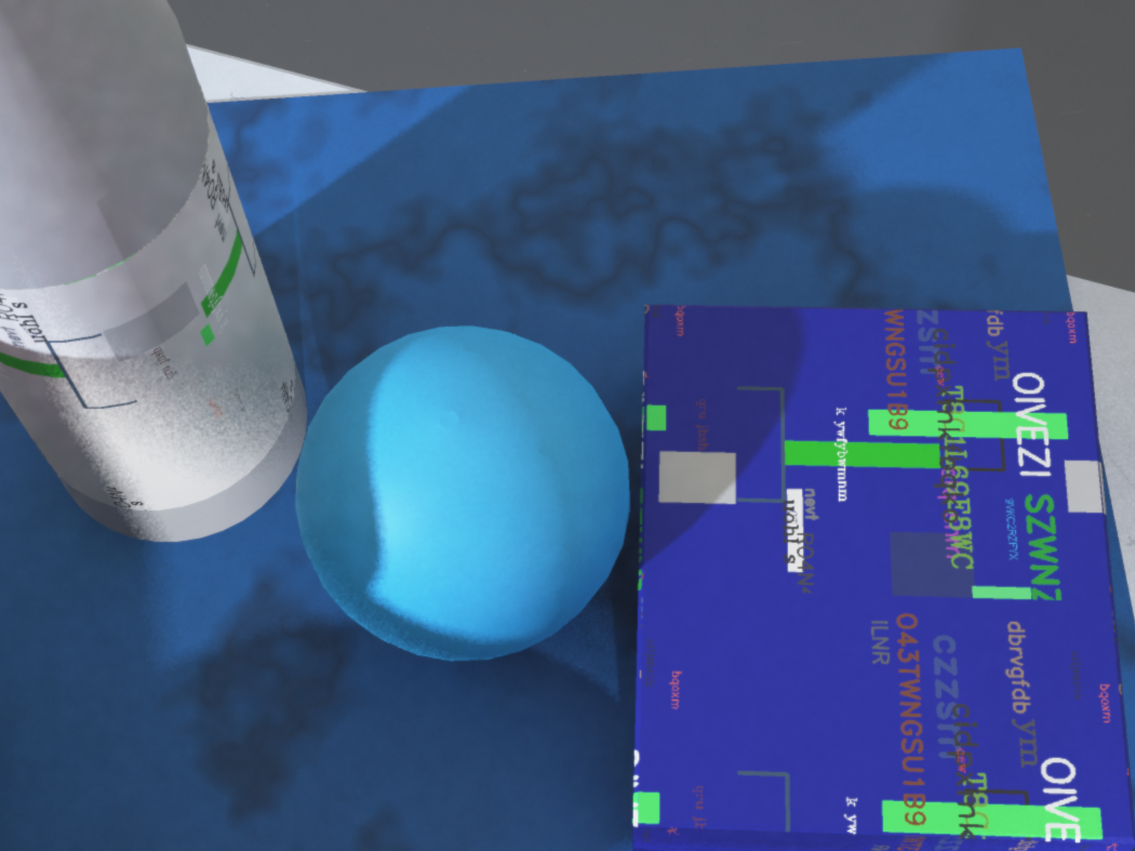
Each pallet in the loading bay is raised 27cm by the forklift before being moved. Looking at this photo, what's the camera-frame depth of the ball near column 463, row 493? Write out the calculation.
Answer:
Real size ≈ 5.4 cm
Edges: (296, 493), (628, 493)
Size in pixels = 628 - 296 = 332 px
Focal length ≈ 1880 px
Depth = focal length × real size / size in pixels = 1880 × 5.4 / 332 = 30.6 cm
